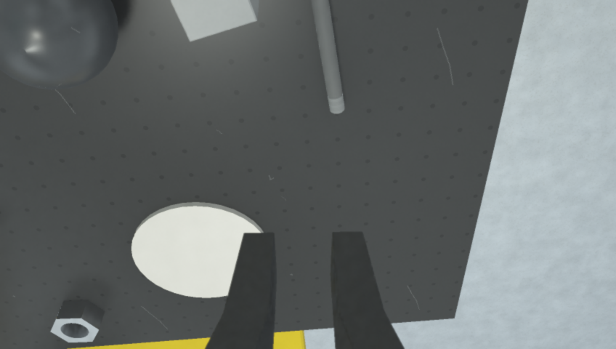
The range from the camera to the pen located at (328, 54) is 24.8cm.
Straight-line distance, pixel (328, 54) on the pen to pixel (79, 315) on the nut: 27.7cm.
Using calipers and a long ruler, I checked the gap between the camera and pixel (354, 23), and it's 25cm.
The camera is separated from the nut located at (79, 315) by 37cm.
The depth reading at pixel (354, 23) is 25cm.
